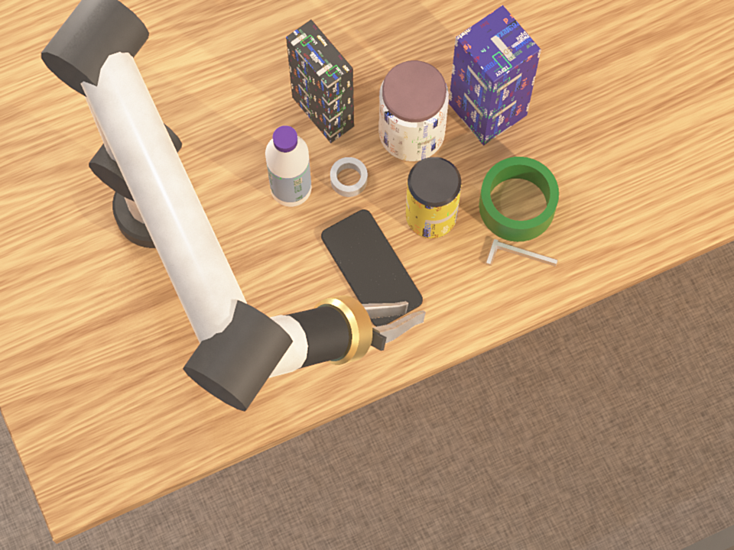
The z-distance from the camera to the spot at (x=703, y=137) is 2.27 m.
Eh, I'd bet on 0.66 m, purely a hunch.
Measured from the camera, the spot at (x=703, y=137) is 2.27 m away.
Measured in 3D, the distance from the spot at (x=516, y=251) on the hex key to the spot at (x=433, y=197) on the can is 0.16 m.
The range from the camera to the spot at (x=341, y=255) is 2.21 m.
